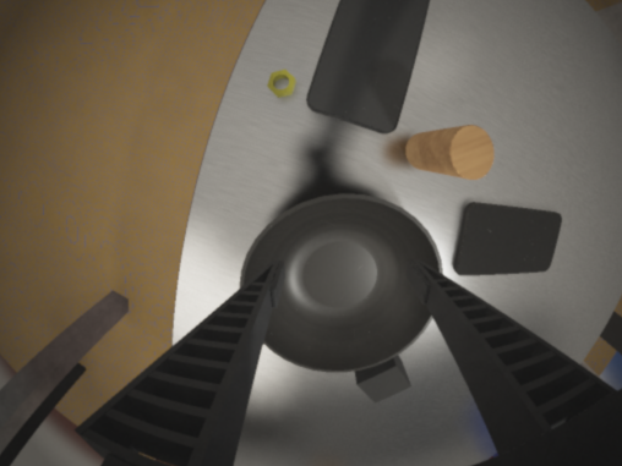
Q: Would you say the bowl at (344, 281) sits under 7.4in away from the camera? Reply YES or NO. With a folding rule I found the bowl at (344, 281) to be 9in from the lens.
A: NO.
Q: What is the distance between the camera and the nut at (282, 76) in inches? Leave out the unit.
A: 7
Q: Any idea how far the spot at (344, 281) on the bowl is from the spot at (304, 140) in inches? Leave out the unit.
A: 4.9
